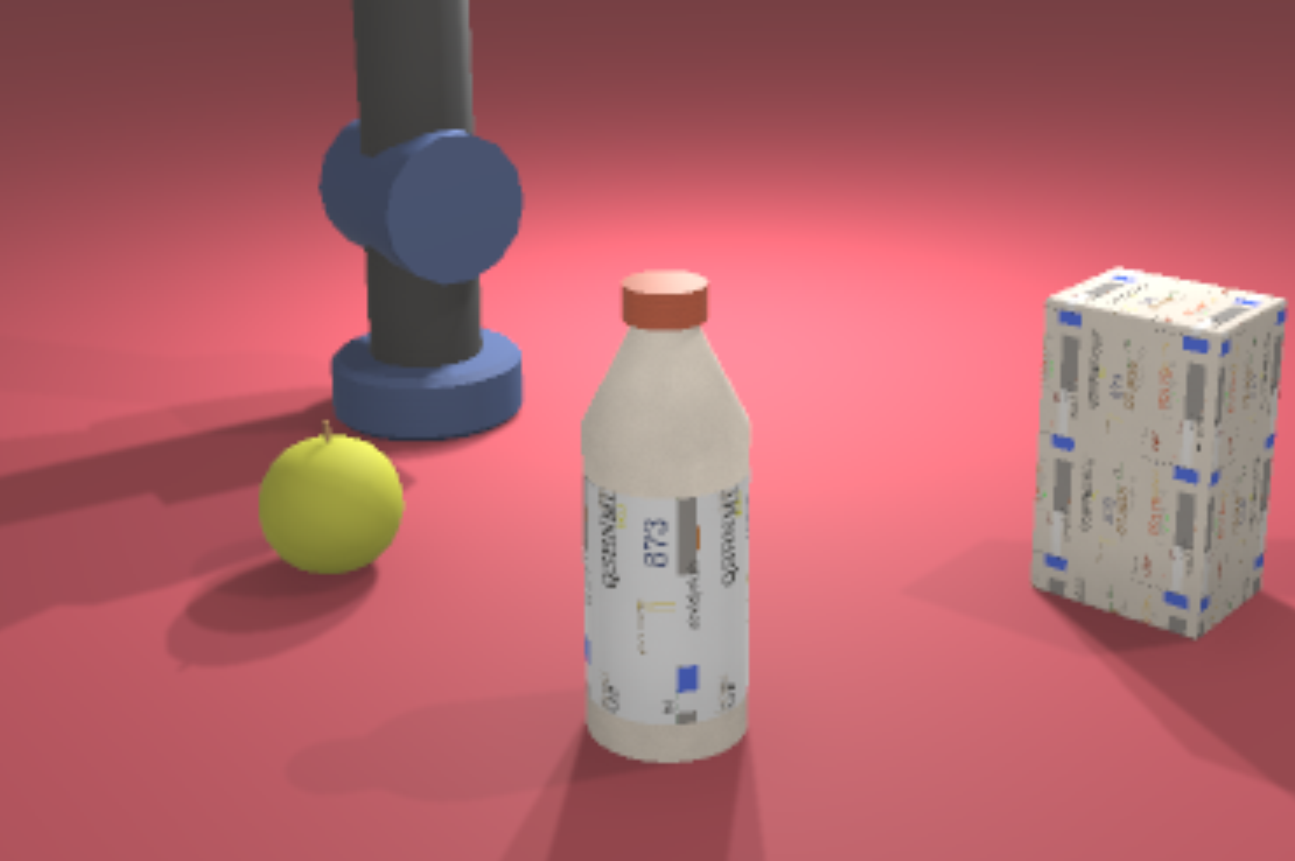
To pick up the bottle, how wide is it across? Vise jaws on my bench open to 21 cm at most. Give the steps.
Distance from the camera ≈ 63.4 cm
Opposite edges: (582, 516), (747, 516)
Size in pixels = 747 − 582 = 165 px
Focal length ≈ 1820 px
Real size = distance from the camera × size in pixels / focal length = 63.4 × 165 / 1820 = 5.7 cm
